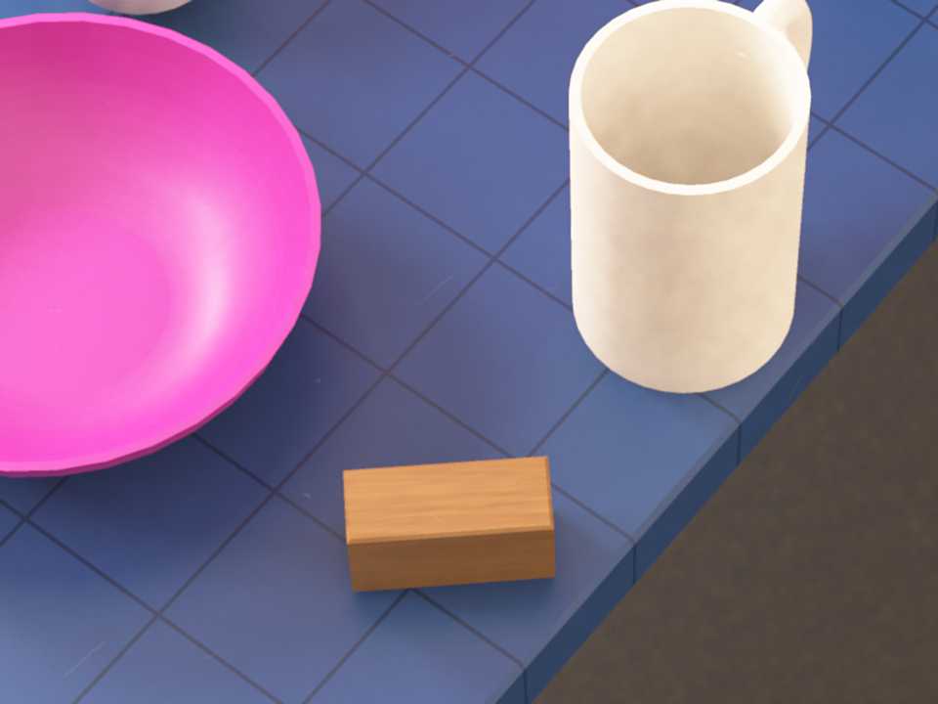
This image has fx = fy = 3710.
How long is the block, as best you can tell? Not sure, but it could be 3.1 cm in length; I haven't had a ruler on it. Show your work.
Depth ~ 108.7 cm
Edges: (346, 531), (552, 516)
Span in the image = sqrt((552 - 346)**2 + (531 - 516)**2) = 207 px
Real span = depth * span in the image / focal length = 108.7 * 207 / 3710 = 6.1 cm
